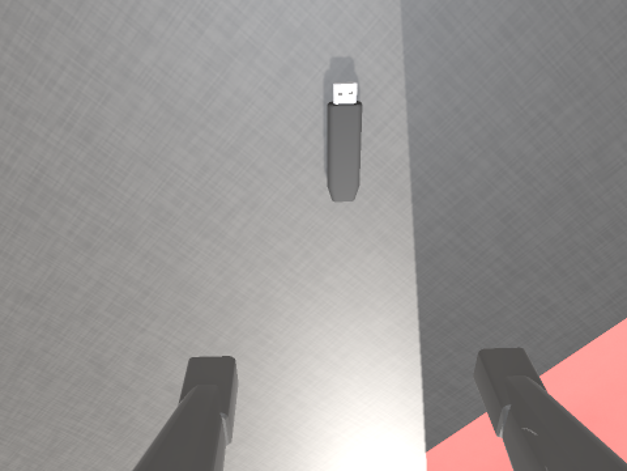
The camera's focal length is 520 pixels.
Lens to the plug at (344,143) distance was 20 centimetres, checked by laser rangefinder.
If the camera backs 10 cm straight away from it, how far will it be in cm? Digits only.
30
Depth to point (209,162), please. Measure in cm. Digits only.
20.8
